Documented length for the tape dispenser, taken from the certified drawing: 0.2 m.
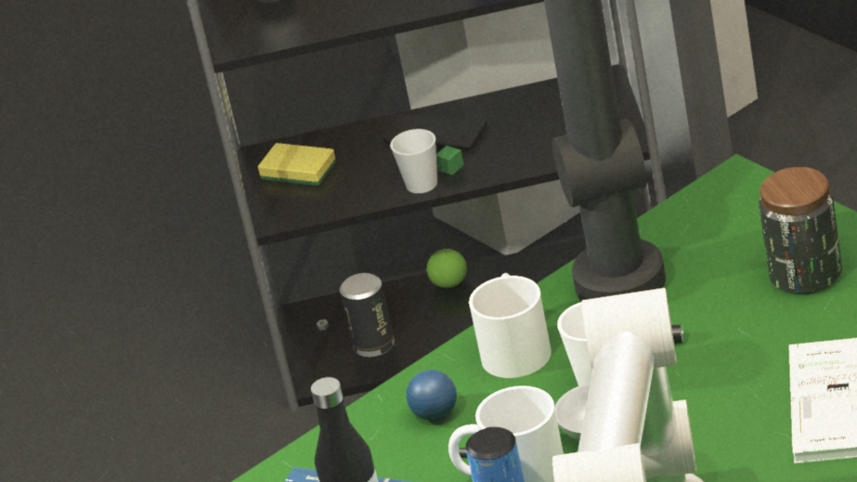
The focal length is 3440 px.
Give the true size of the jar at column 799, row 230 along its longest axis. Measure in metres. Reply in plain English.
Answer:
About 0.14 m, I think.
